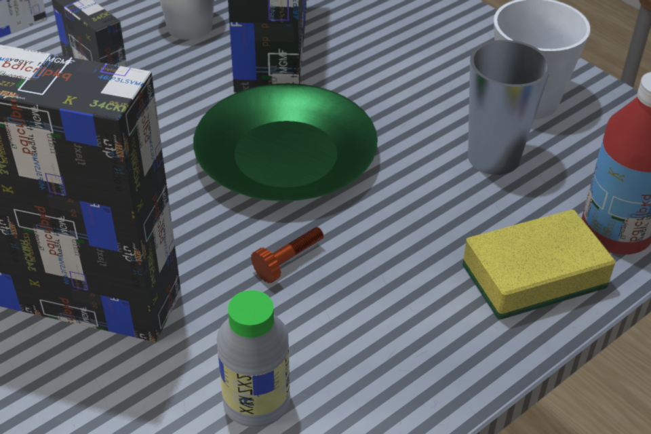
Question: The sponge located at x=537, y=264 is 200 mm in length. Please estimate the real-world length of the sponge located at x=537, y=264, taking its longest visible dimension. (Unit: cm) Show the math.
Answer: Real size ≈ 20.0 cm (given)
So the length is 20.0 cm.
